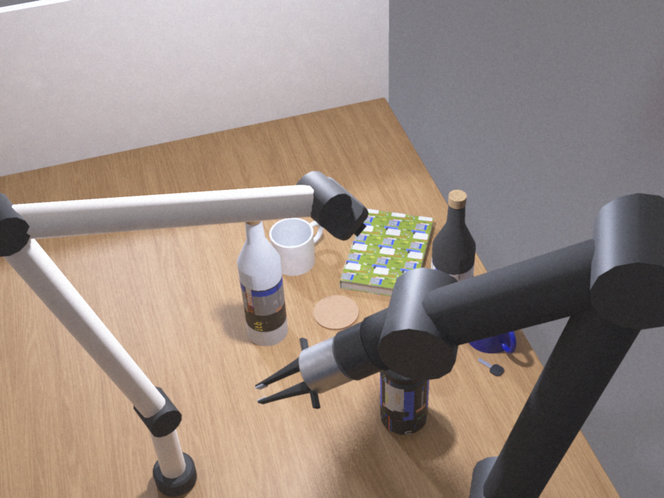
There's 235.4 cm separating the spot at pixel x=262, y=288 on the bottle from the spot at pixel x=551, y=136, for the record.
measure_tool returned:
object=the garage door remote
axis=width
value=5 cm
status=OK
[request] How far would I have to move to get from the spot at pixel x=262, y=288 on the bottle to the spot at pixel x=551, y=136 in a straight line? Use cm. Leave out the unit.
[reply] 235.4
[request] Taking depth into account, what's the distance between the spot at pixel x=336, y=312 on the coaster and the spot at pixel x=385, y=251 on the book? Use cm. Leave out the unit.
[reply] 22.3
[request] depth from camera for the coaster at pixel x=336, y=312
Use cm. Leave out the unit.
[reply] 226.6
